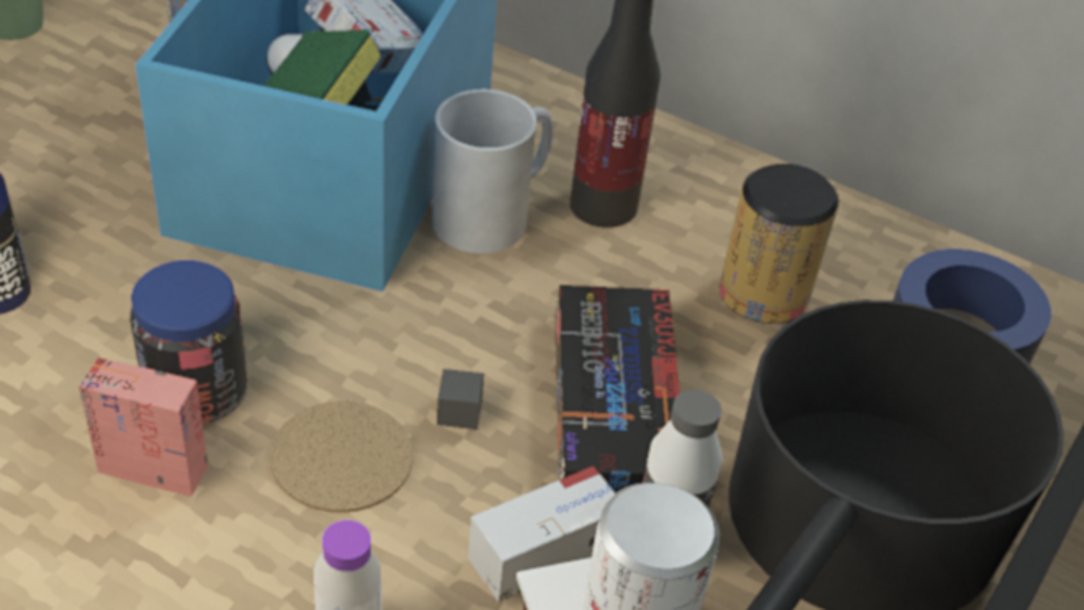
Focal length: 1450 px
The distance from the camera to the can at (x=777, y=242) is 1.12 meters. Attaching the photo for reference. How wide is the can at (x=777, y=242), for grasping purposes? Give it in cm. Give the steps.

Distance = 112.0 cm (given)
Opposite edges: (731, 231), (823, 254)
Size in pixels = sqrt((823 - 731)^2 + (254 - 231)^2) = 95 px
Real size = distance * size in pixels / focal length = 112.0 * 95 / 1450 = 7.3 cm
